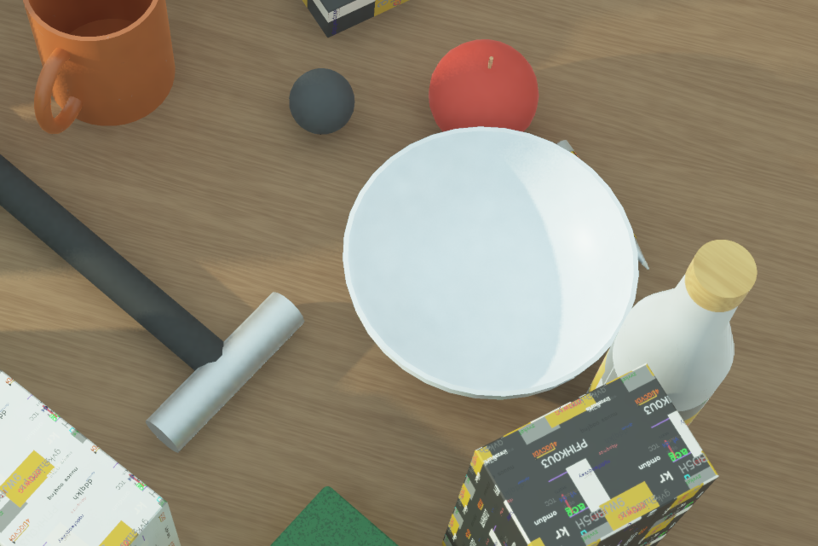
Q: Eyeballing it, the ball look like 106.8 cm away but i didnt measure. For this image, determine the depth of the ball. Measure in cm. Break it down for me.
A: Actual size ≈ 4.2 cm
Opposite edges: (289, 101), (354, 101)
Apparent size = 354 - 289 = 65 px
Focal length ≈ 1440 px
Distance from the camera = focal length * actual size / apparent size = 1440 * 4.2 / 65 = 93.0 cm
